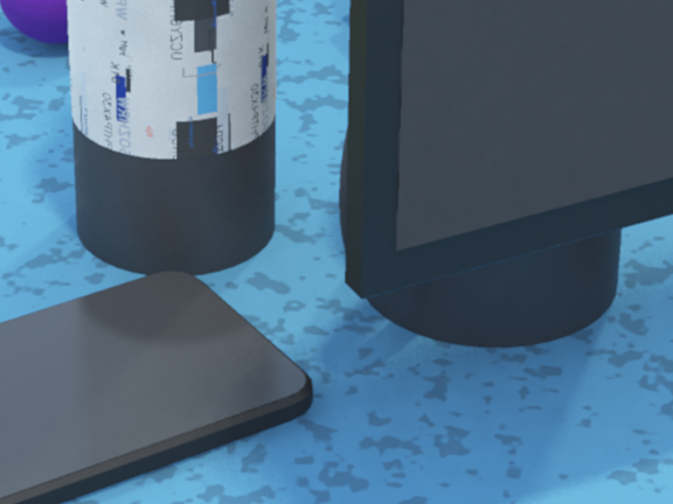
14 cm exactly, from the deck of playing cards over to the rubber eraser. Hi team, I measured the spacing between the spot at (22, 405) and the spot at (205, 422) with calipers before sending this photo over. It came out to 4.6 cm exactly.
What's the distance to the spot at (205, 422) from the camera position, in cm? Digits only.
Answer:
70.6
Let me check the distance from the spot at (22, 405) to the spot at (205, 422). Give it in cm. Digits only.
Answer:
4.6
